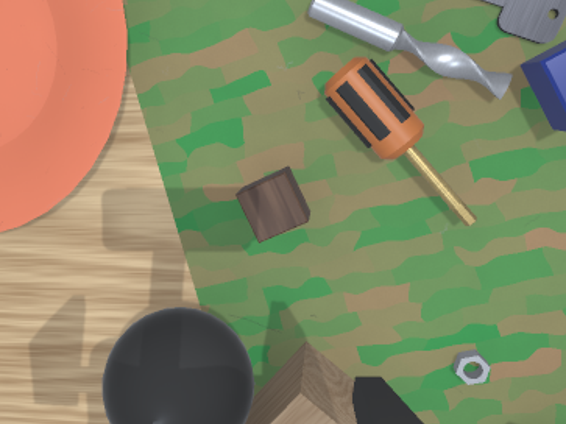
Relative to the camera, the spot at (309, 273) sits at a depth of 273 millimeters.
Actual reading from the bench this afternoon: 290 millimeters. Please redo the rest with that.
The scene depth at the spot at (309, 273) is 290 millimeters.
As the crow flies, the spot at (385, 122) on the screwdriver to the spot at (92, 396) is 217 millimeters.
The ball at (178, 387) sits 235 millimeters from the camera.
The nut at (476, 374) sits 289 millimeters from the camera.
